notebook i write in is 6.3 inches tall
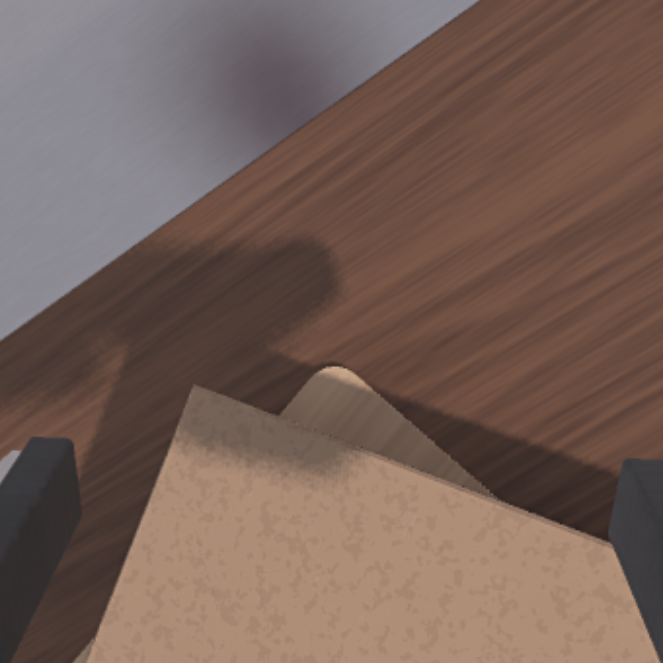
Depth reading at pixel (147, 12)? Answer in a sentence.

The camera depth at pixel (147, 12) is 48.4 inches.

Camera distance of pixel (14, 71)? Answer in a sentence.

Pixel (14, 71) is at a depth of 50.7 inches.

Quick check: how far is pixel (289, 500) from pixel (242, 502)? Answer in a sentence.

A string stretched from pixel (289, 500) to pixel (242, 502) would measure 0.4 inches.

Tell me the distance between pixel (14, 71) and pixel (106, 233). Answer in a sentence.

Measured in 3D, the distance from pixel (14, 71) to pixel (106, 233) is 12.6 inches.

